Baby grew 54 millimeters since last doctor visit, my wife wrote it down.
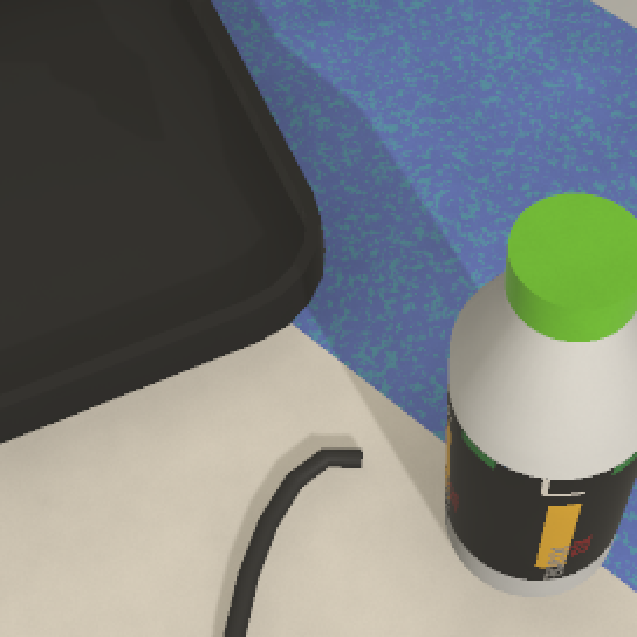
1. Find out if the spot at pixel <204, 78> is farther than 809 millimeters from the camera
Nope
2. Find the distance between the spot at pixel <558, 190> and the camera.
About 428 millimeters
